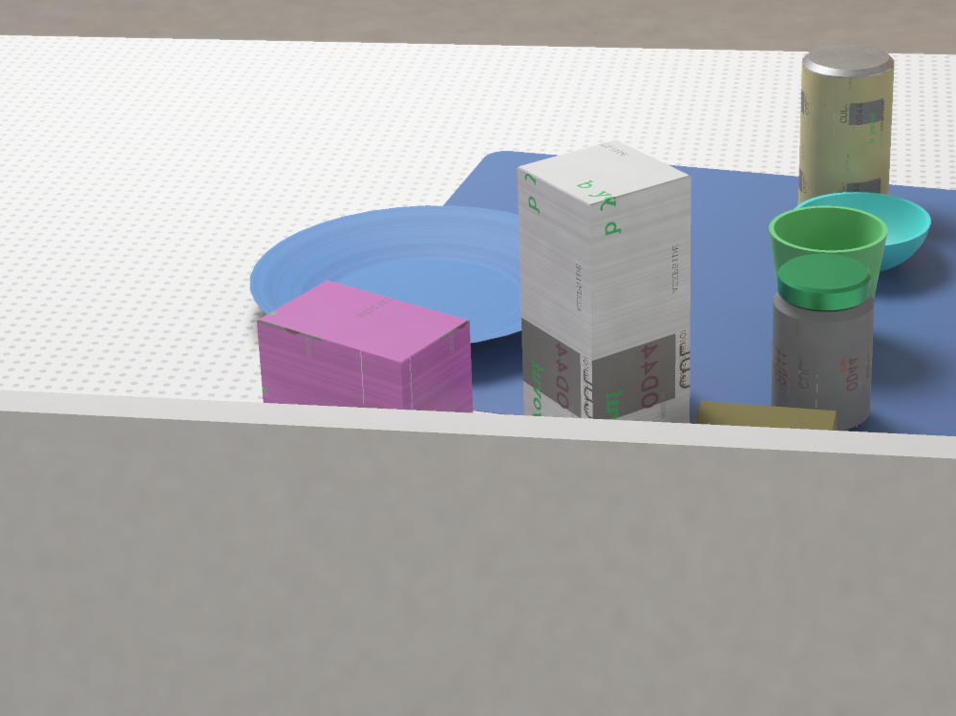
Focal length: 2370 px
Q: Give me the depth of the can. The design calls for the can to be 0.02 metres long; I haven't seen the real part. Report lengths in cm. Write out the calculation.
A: Physical size: about 10.8 cm
Edges: (844, 192), (848, 43)
Apparent size = sqrt((848 - 844)^2 + (192 - 43)^2) = 149 px
Depth = focal length * physical size / apparent size = 2370 * 10.8 / 149 = 171.8 cm
